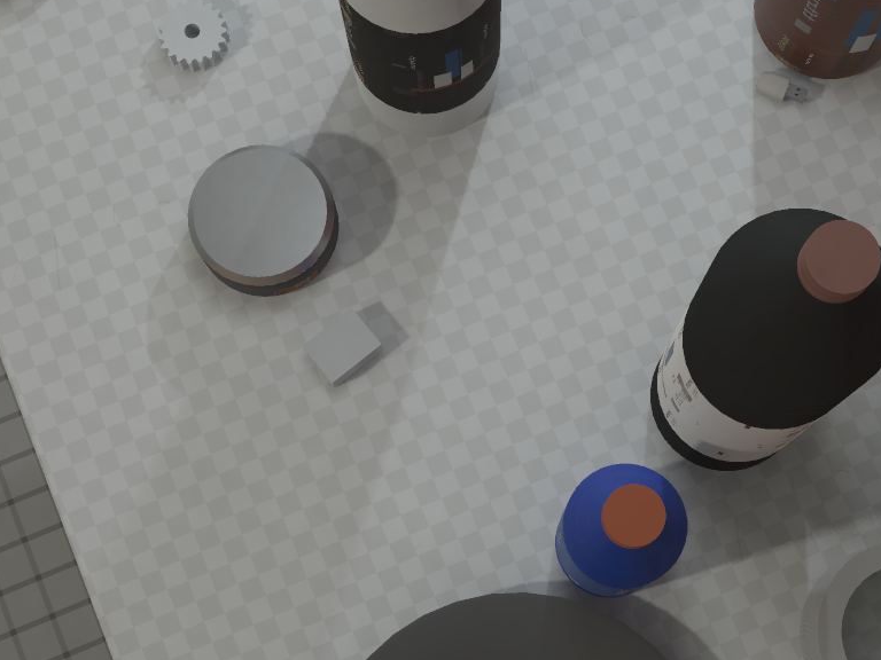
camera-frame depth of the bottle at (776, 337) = 65 cm
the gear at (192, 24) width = 4 cm
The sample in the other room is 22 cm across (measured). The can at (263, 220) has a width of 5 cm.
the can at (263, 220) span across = 5 cm
